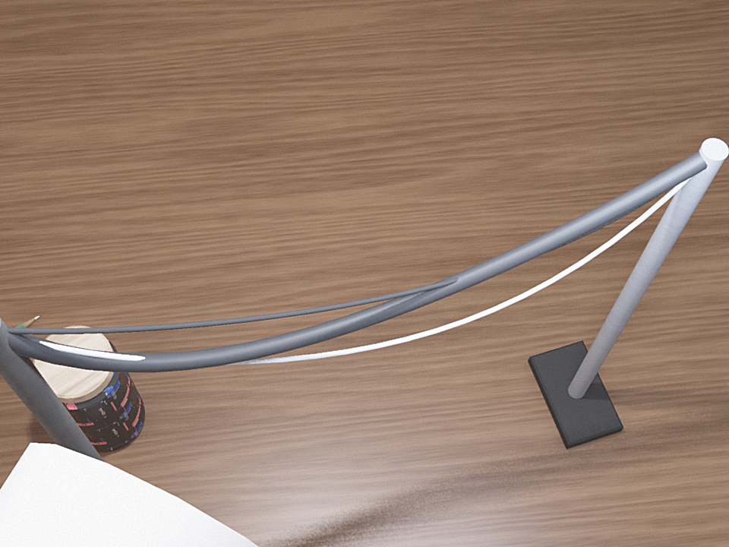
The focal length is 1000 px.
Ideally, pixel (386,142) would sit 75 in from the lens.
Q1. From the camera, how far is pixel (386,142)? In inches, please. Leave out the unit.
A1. 42.4

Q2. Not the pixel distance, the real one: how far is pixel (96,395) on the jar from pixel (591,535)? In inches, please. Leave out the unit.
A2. 17.5

